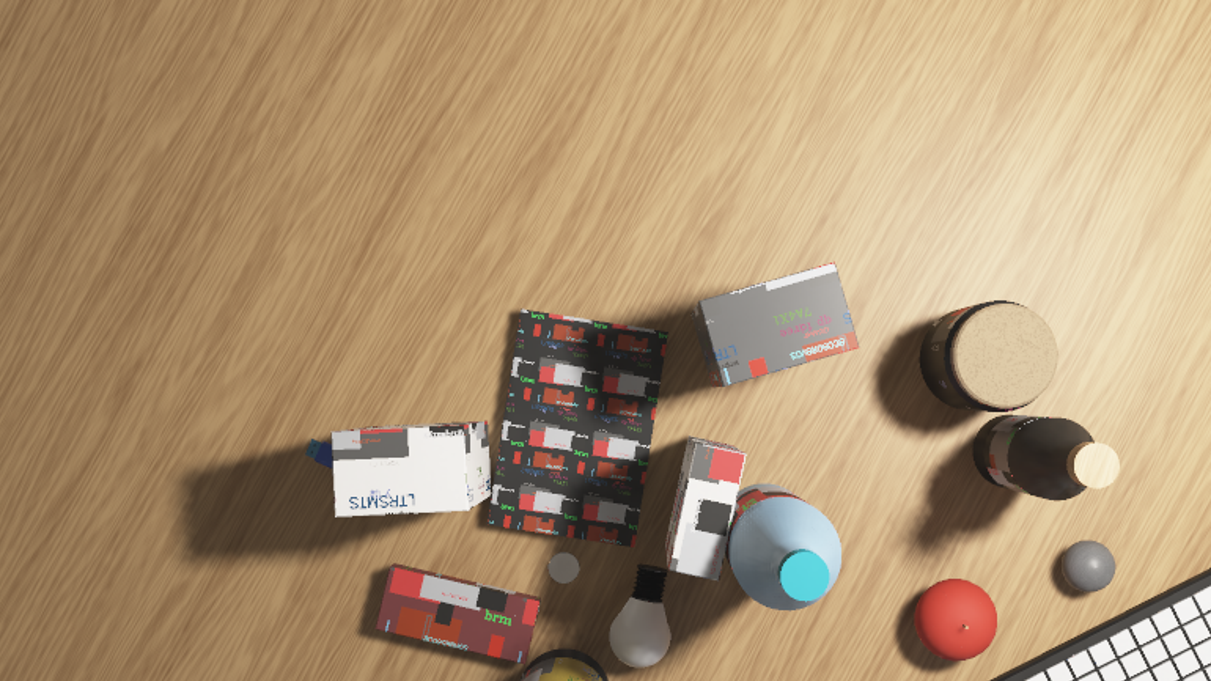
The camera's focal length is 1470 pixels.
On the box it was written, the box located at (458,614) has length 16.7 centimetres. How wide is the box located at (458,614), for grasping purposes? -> 7.2 centimetres.
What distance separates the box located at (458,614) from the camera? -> 160.6 centimetres.
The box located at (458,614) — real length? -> 16.7 centimetres.
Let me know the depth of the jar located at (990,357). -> 147.3 centimetres.
